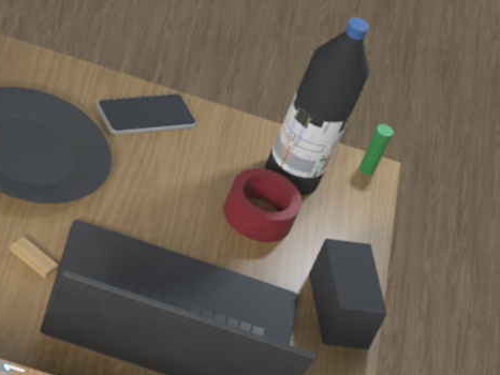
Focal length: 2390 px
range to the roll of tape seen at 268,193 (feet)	11.8
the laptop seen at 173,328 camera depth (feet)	10.3
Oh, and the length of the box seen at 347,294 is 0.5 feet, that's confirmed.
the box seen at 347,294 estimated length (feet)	0.5
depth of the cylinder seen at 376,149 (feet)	11.5
